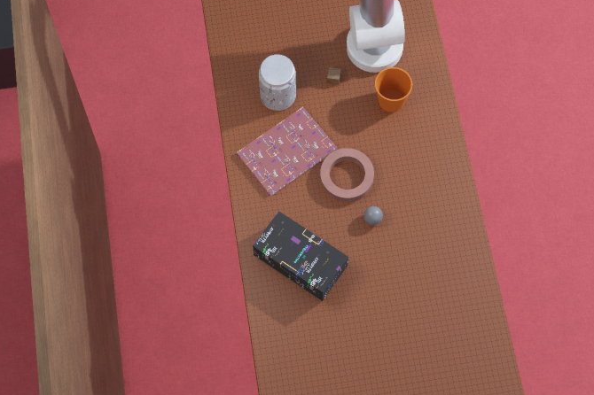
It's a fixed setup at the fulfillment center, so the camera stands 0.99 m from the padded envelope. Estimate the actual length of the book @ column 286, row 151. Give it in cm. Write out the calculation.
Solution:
Distance ≈ 285.9 cm
Opposite edges: (254, 174), (320, 127)
Span in pixels = sqrt((320 - 254)^2 + (174 - 127)^2) = 81 px
Focal length ≈ 1330 px
Real span = distance * span in pixels / focal length = 285.9 * 81 / 1330 = 17.4 cm
